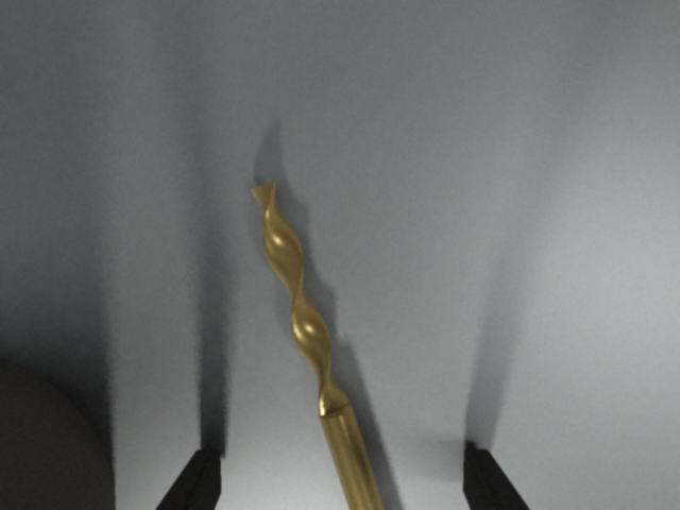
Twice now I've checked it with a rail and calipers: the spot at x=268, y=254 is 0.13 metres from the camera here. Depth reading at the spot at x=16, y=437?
0.118 metres

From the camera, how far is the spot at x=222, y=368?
0.139 metres

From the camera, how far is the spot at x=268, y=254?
0.13 metres

